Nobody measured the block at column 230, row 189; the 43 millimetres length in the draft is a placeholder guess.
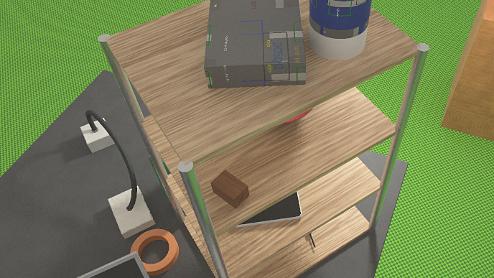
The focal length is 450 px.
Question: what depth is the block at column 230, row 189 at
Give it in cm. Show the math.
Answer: Real size ≈ 5.8 cm
Edges: (216, 178), (244, 199)
Size in pixels = √((244 - 216)² + (199 - 178)²) = 35 px
Distance = focal length · real size / size in pixels = 450 · 5.8 / 35 = 74.6 cm
